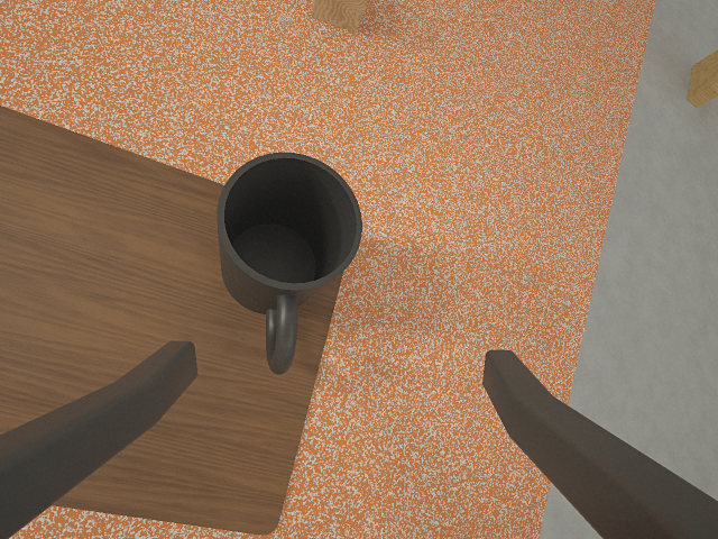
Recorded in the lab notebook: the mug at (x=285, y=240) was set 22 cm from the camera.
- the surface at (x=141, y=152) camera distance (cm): 21
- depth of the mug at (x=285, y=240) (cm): 22
